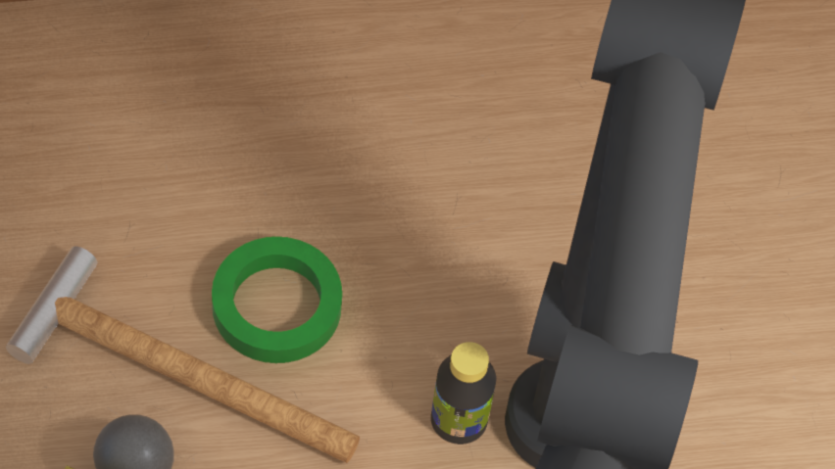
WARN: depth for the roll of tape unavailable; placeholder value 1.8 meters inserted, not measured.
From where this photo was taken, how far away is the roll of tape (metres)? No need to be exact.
2 meters
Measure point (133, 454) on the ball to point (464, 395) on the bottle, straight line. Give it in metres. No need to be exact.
0.3 meters
